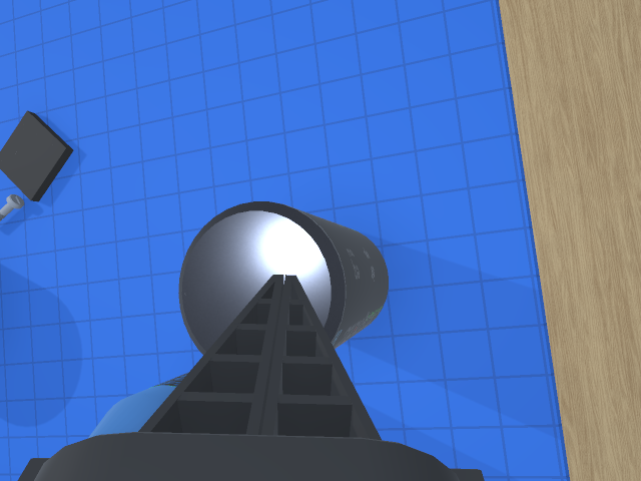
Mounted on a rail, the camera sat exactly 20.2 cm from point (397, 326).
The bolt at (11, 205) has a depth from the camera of 25.4 cm.
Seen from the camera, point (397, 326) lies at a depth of 20.2 cm.
